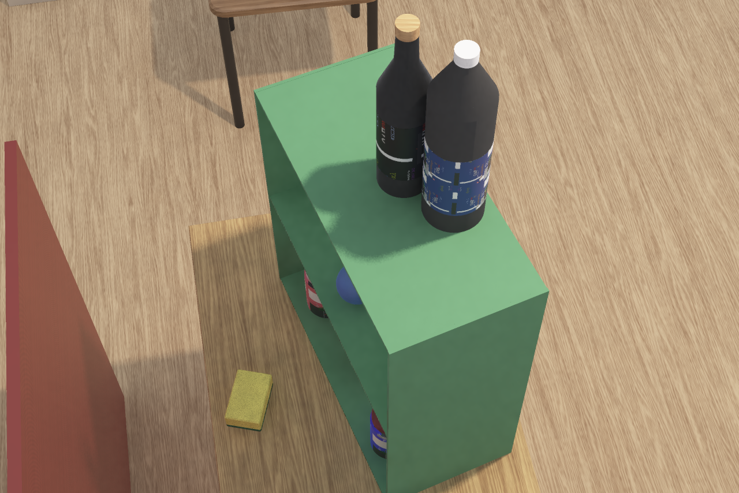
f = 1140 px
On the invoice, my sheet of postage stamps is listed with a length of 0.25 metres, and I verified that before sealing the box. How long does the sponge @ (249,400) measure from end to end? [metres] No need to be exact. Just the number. 0.1
